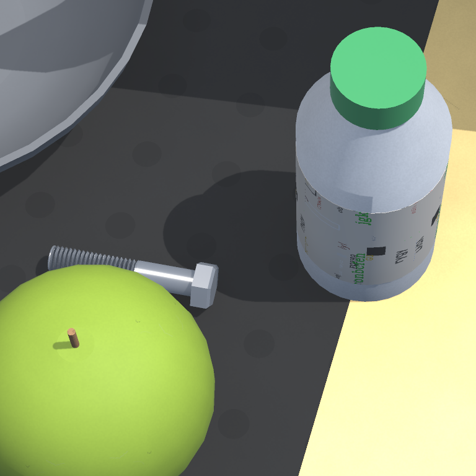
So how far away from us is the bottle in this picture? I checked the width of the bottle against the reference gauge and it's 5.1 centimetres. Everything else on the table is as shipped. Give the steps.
True span ≈ 5.1 cm (from the question)
Opposite edges: (295, 164), (447, 164)
Span in the image = 447 − 295 = 152 px
Focal length ≈ 1620 px
Depth = focal length × true span / span in the image = 1620 × 5.1 / 152 = 54.4 cm
